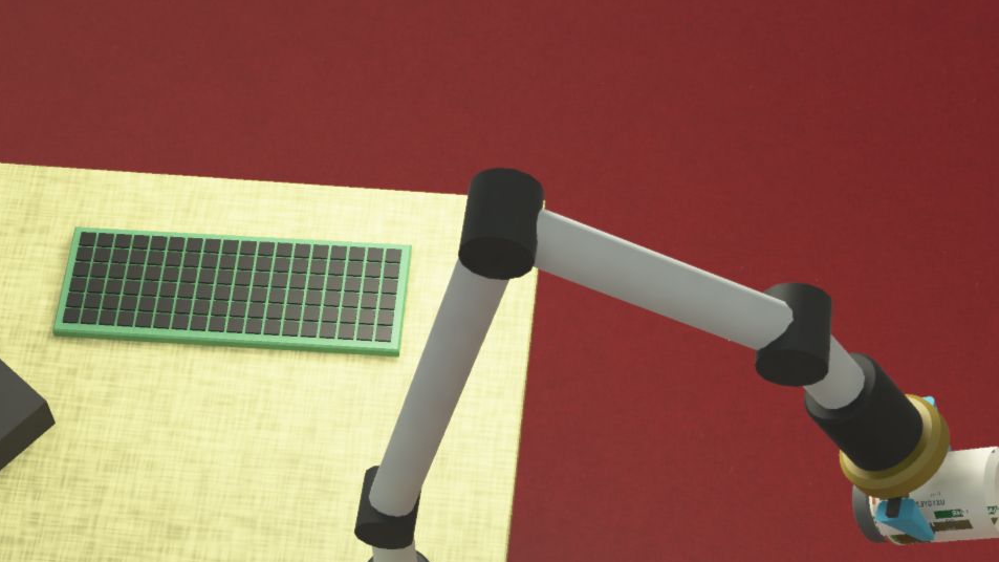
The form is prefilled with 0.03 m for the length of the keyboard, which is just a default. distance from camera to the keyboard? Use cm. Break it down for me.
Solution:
Real span ~ 35.9 cm
Edge pixels: (63, 280), (406, 300)
Span in pixels = sqrt((406 - 63)**2 + (300 - 280)**2) = 344 px
Focal length ~ 2090 px
Depth = focal length * real span / span in pixels = 2090 * 35.9 / 344 = 218.1 cm
